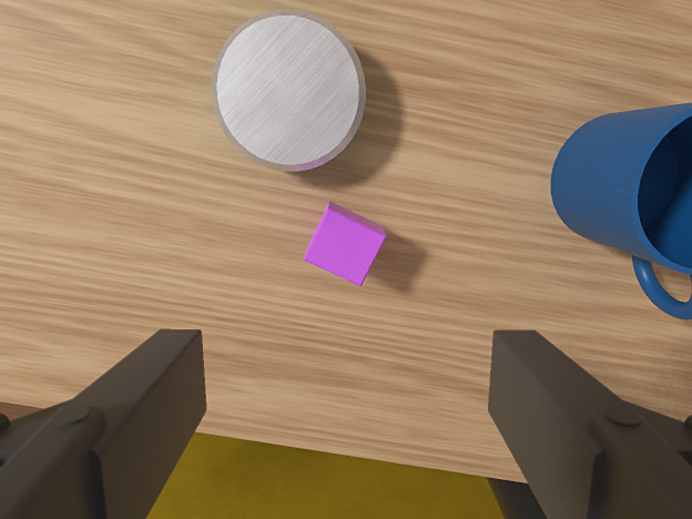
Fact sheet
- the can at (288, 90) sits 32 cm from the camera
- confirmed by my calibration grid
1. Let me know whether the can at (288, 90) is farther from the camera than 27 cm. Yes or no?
yes
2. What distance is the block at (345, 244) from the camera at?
about 34 cm
